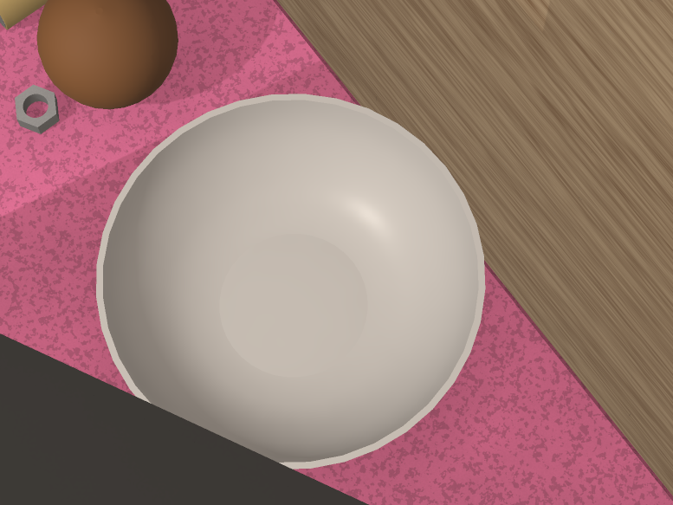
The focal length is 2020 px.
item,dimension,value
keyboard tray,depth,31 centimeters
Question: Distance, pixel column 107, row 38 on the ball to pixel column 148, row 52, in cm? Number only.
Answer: 2.1

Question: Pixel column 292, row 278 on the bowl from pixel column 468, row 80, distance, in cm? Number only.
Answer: 38.6

